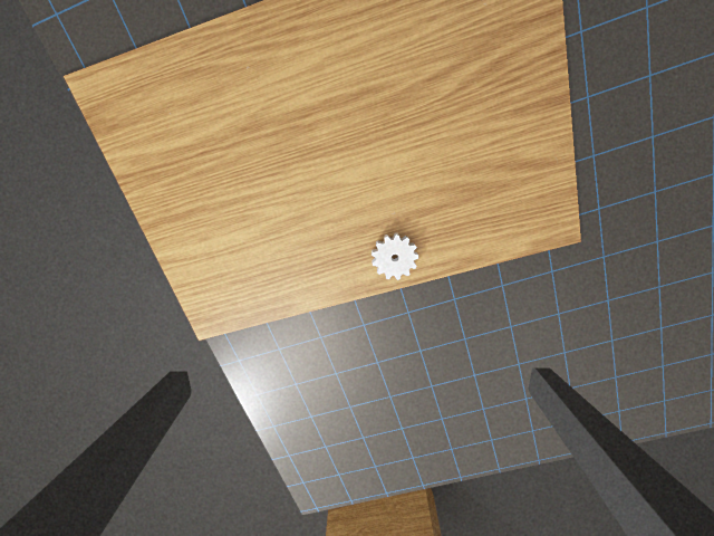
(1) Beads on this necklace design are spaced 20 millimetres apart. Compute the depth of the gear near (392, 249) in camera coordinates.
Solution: Approx. 352 millimetres.
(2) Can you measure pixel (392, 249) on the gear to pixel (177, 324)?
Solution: Approx. 1261 millimetres.
